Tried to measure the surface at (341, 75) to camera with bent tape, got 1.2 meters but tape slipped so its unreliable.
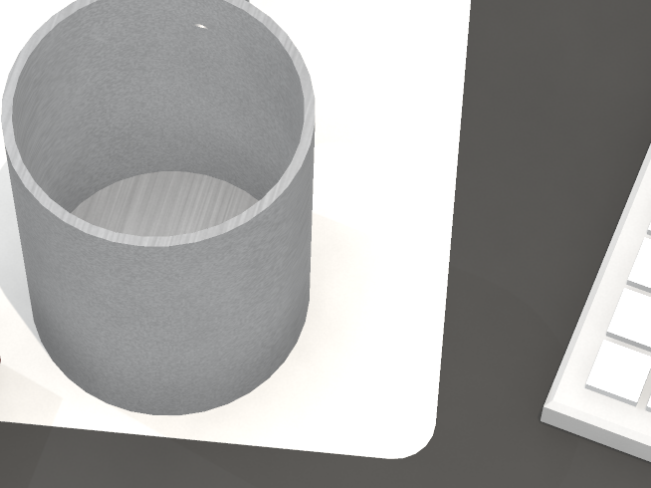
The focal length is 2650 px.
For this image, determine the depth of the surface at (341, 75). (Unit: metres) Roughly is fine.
0.86 meters
